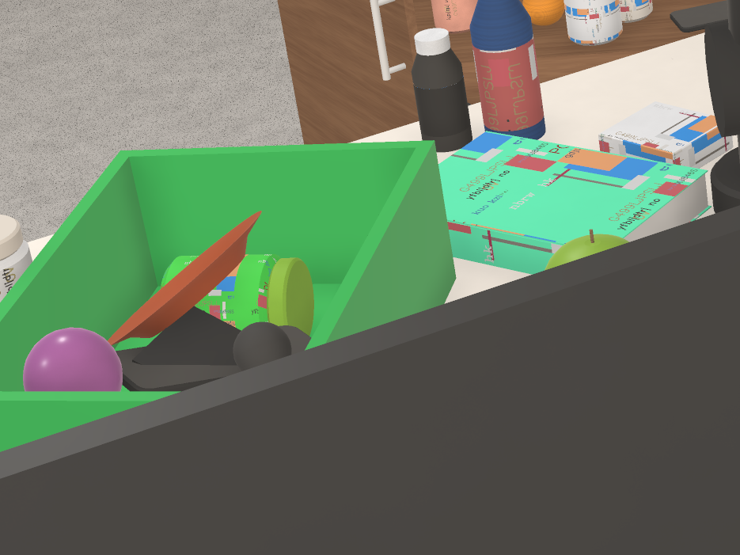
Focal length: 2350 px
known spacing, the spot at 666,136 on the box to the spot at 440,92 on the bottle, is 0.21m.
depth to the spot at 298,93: 3.71m
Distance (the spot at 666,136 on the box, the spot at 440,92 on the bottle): 0.21m
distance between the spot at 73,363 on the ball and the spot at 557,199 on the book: 0.49m
